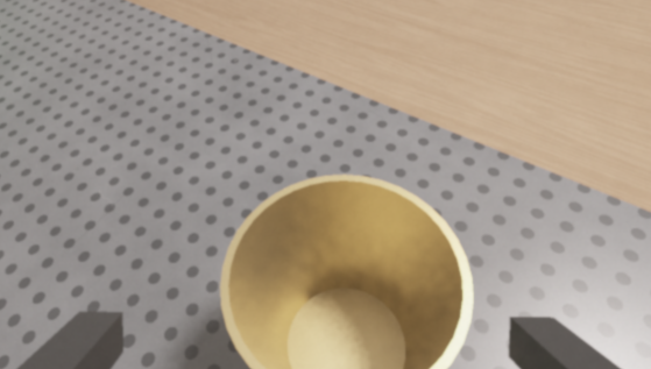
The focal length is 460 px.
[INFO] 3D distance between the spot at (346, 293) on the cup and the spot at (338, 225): 50 mm.
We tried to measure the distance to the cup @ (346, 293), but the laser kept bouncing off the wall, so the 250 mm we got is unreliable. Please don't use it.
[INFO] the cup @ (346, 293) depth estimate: 247 mm.
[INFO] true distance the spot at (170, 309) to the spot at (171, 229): 51 mm.
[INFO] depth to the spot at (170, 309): 249 mm.
